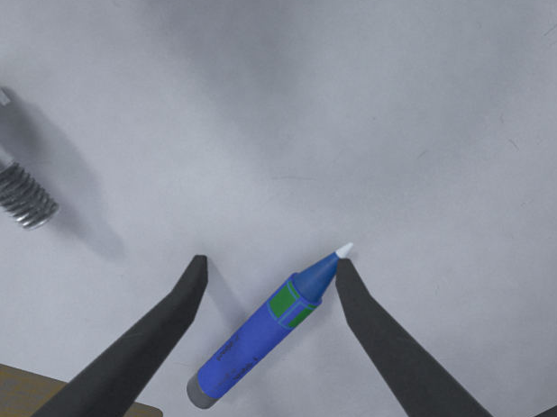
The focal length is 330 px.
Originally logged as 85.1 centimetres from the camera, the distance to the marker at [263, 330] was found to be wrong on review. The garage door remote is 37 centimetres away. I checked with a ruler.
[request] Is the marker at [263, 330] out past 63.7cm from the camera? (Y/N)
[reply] N
